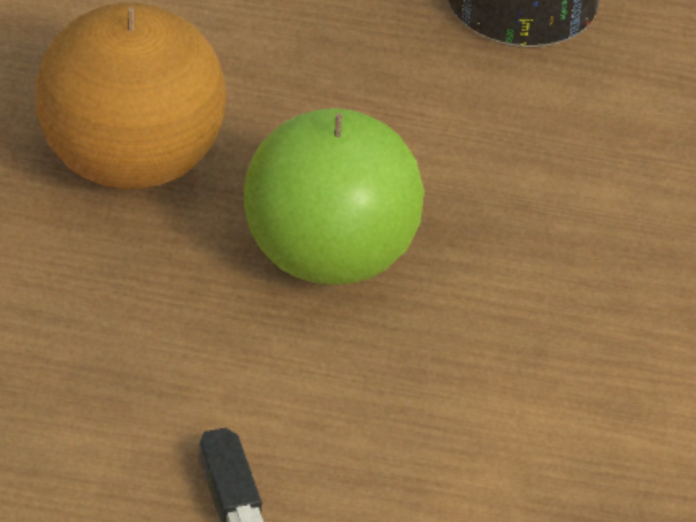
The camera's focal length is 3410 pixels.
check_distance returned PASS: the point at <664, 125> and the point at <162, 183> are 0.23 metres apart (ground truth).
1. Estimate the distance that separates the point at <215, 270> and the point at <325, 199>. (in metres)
about 0.07 metres
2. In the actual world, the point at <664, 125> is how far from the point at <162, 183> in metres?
0.23 metres
